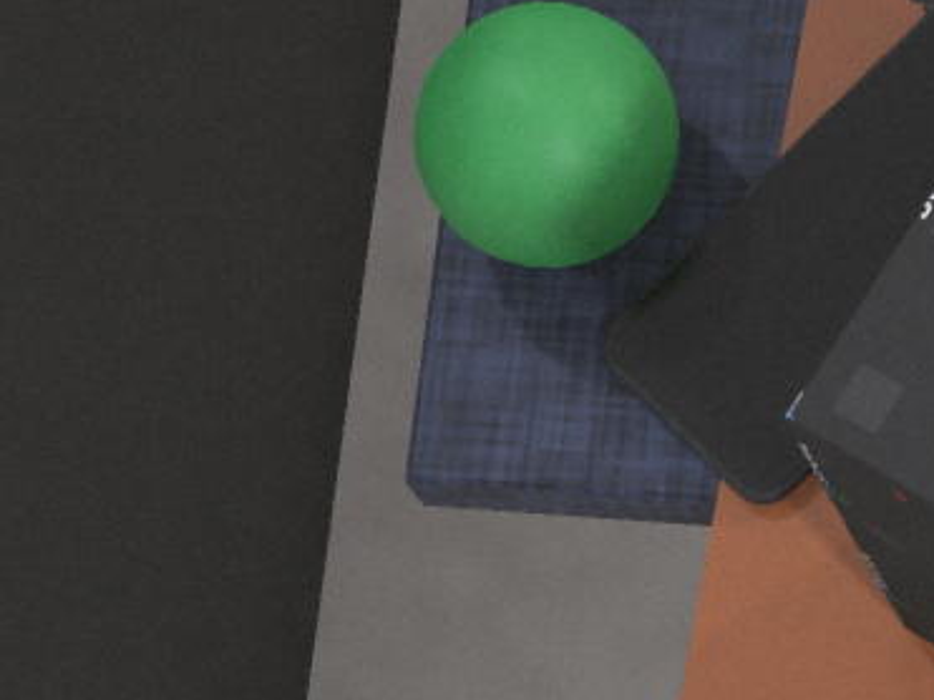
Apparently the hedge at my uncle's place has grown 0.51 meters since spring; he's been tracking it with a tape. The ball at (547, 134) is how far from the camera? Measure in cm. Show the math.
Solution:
Actual size ≈ 7.2 cm
Edge pixels: (414, 134), (678, 134)
Size in pixels = 678 - 414 = 264 px
Focal length ≈ 6600 px
Distance = focal length × actual size / size in pixels = 6600 × 7.2 / 264 = 180.0 cm
